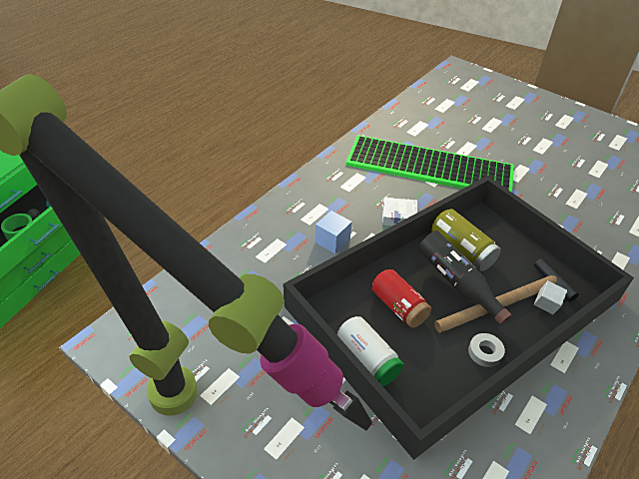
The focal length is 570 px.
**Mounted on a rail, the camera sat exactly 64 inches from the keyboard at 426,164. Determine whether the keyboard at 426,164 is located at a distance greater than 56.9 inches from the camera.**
yes

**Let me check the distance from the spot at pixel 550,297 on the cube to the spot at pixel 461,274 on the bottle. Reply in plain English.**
I get 7.8 inches.

